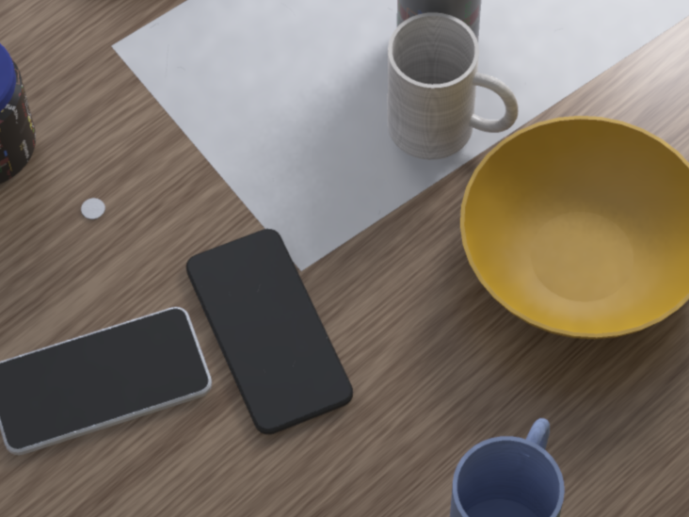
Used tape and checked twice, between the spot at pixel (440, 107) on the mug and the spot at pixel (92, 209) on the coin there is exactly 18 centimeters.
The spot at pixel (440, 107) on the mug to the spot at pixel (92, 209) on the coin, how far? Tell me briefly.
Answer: 18 centimeters, as you mentioned.
